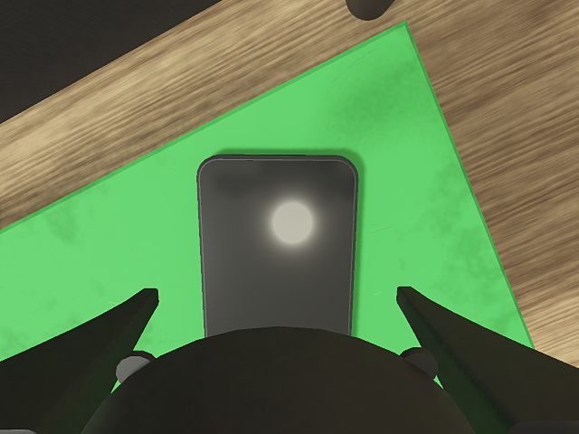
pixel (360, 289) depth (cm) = 20.4
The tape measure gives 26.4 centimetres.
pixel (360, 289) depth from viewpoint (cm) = 26.4
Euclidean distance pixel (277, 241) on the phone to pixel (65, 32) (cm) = 78.4
